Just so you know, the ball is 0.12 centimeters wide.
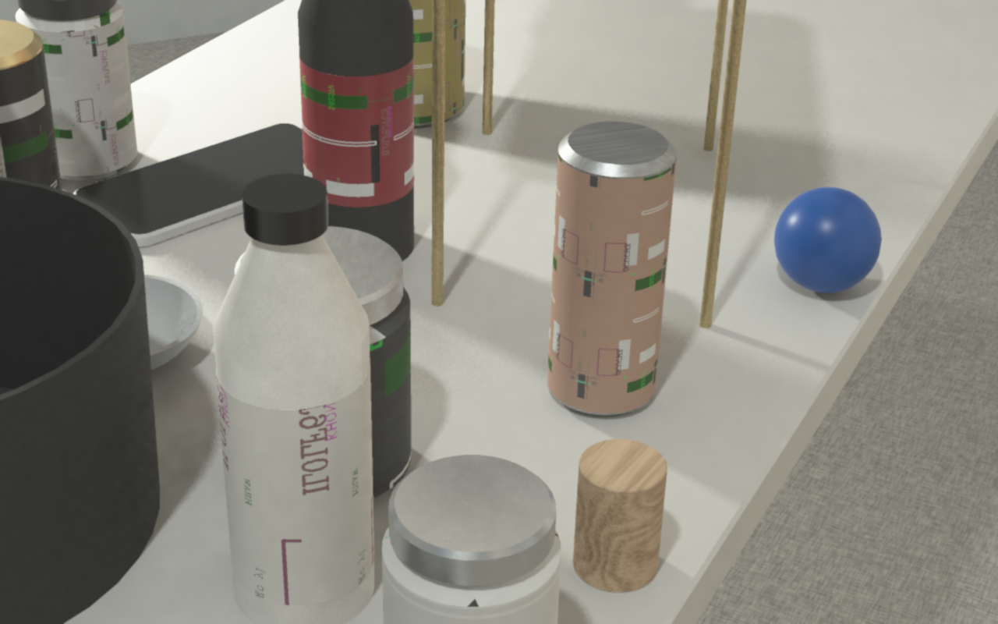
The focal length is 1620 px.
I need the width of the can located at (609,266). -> About 5.1 centimeters
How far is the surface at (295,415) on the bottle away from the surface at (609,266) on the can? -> About 19.5 centimeters
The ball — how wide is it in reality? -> It looks closer to 5.5 centimeters, so I'd double-check that 0.12 centimeters.
